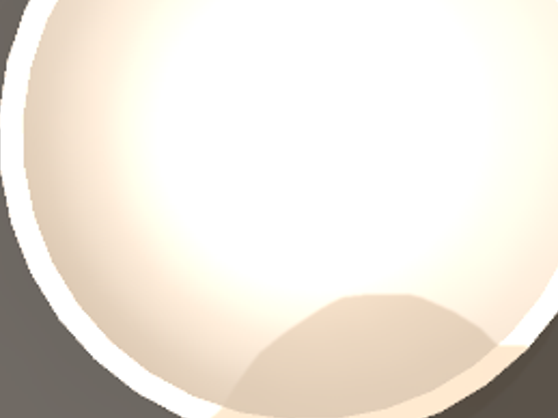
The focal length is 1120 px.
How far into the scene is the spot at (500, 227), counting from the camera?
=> 15.7cm
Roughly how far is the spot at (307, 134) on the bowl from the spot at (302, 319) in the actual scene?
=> 2.7cm
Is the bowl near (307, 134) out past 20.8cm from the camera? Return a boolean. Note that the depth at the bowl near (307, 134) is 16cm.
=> false
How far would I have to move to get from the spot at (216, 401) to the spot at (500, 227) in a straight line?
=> 4.6cm
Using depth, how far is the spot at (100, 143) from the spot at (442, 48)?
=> 5cm
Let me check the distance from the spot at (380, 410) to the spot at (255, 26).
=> 5.6cm
